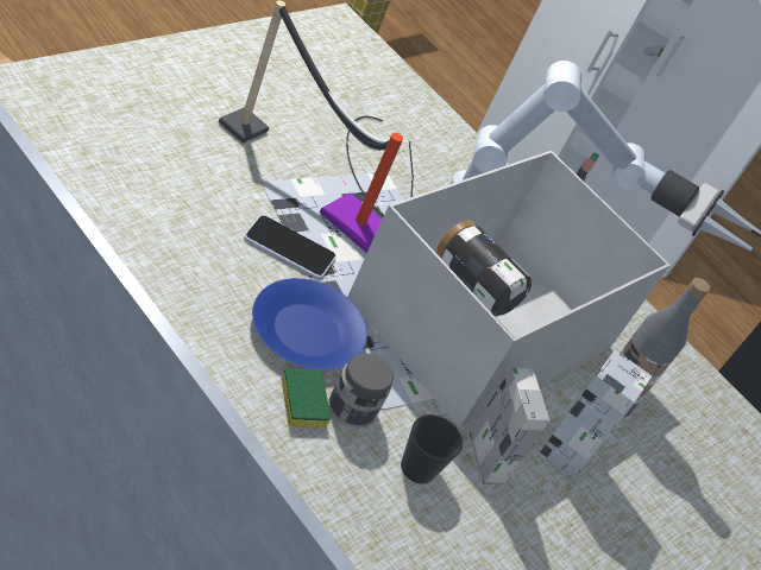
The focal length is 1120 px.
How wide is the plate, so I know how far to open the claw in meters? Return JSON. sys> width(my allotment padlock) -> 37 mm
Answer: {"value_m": 0.19}
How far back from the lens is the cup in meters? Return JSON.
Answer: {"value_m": 1.71}
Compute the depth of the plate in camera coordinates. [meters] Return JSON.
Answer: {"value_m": 1.83}
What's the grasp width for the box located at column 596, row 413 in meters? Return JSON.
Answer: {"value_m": 0.07}
